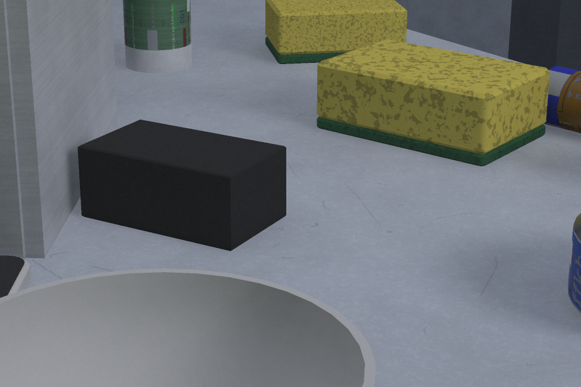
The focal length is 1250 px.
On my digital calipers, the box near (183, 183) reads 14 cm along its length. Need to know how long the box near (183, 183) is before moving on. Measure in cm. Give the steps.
Physical size = 14.0 cm, as given
Answer: 14.0 cm
